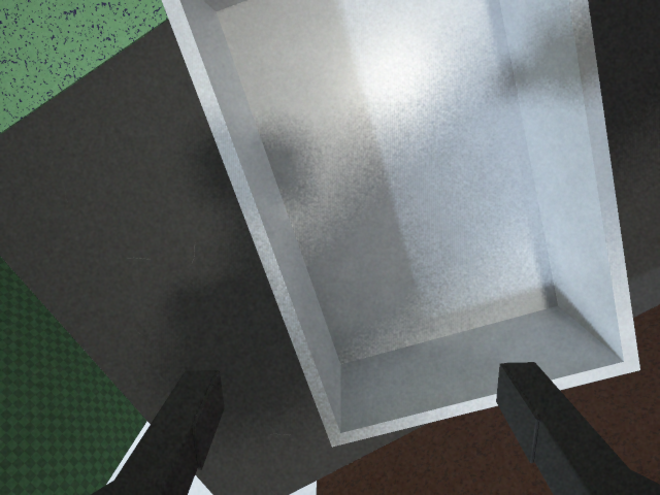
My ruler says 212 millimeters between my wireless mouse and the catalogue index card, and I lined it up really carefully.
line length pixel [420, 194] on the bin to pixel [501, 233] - 57 millimeters
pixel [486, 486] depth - 379 millimeters
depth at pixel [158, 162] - 265 millimeters
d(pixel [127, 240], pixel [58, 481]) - 433 millimeters
